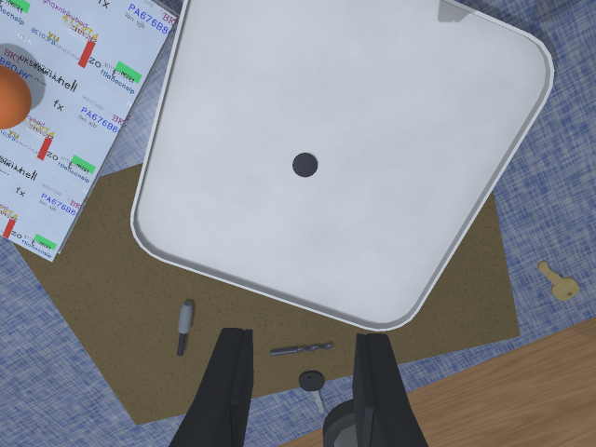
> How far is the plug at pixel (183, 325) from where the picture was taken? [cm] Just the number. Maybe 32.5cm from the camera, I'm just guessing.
44.2
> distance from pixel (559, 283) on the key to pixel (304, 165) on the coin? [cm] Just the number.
23.8
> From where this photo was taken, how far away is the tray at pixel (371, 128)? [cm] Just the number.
36.4
